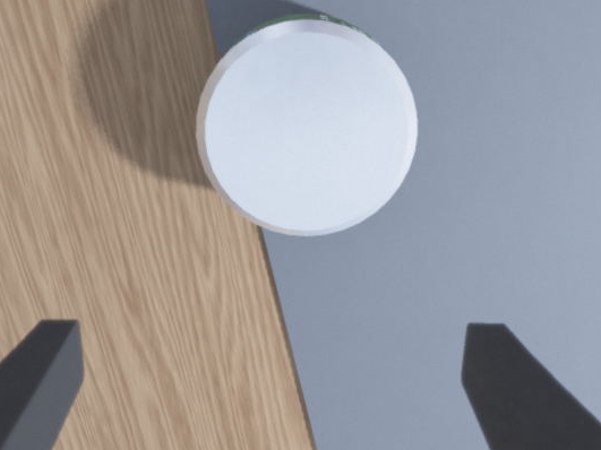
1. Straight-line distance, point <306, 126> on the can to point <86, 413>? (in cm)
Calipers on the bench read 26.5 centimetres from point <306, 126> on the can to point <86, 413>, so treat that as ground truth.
26.5 centimetres
